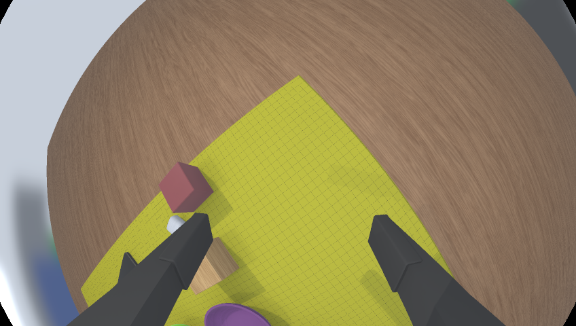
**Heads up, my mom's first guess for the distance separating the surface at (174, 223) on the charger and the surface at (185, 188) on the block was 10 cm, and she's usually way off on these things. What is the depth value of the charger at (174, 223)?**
21.9 cm

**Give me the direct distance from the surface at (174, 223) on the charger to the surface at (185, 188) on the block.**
6.3 cm

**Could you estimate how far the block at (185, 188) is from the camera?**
19.8 cm

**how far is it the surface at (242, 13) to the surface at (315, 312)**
199.9 cm

